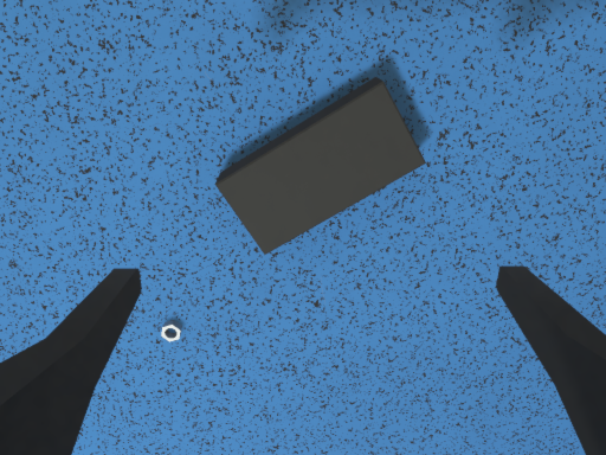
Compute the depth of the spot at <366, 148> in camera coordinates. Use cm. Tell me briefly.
Roughly 21.2cm.

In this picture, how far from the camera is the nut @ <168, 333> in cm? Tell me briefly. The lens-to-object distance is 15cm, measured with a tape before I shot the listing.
The stated value is 15cm.

